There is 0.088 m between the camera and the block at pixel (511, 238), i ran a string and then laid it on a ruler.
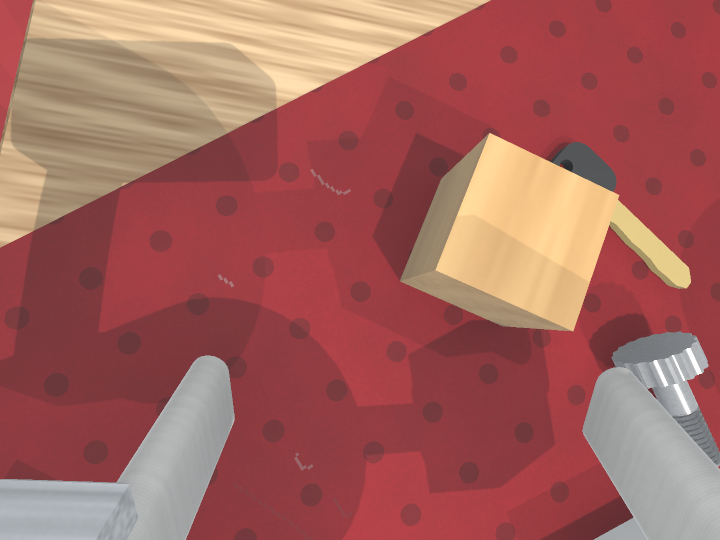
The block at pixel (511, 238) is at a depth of 0.088 m.
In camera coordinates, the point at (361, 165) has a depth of 0.118 m.
